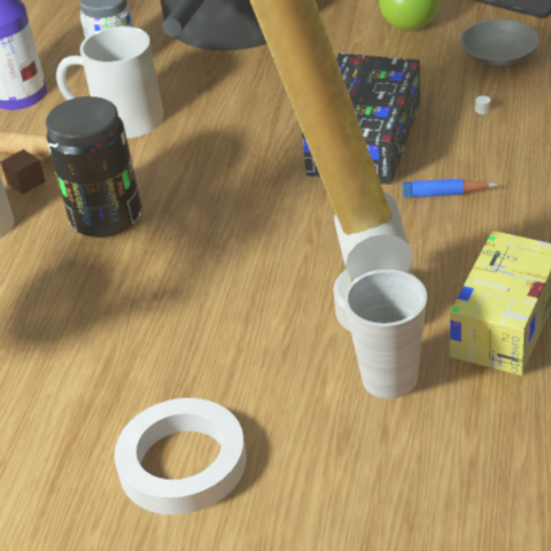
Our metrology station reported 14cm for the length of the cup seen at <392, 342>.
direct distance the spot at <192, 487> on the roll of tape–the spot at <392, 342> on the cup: 25cm.
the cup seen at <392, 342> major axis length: 14cm.
